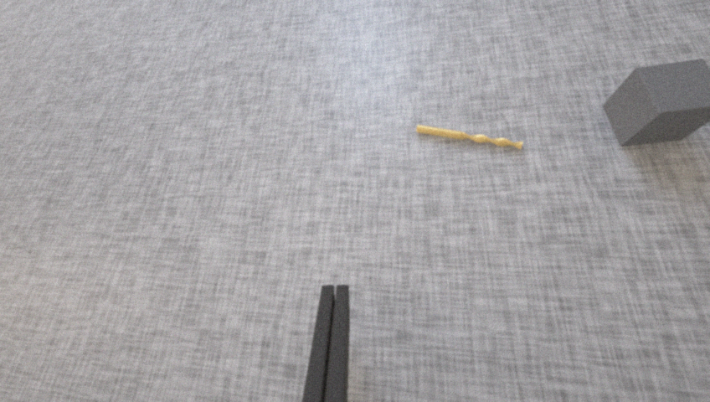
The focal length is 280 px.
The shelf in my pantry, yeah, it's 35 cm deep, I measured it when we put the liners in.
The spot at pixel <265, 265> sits 14.5 cm from the camera.
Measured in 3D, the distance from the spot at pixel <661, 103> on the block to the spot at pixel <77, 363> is 29.1 cm.
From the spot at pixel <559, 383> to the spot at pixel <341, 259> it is 9.7 cm.
